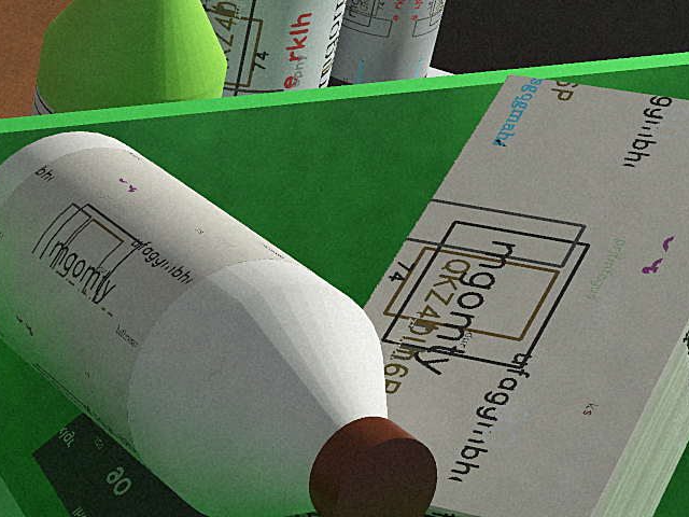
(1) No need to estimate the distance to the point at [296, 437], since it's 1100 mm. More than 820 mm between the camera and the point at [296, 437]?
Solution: yes
